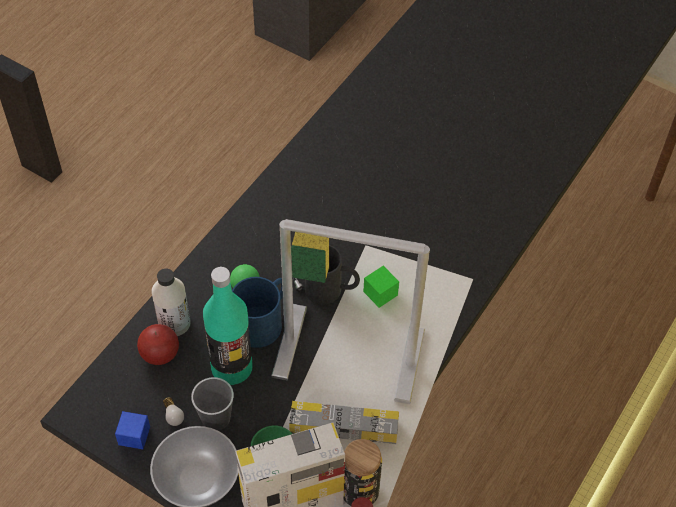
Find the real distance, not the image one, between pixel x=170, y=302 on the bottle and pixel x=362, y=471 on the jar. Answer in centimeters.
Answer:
about 48cm
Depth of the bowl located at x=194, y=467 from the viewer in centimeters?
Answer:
about 202cm
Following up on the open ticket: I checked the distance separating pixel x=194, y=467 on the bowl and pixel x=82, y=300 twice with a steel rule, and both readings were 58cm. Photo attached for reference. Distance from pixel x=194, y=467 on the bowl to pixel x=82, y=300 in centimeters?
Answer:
58cm
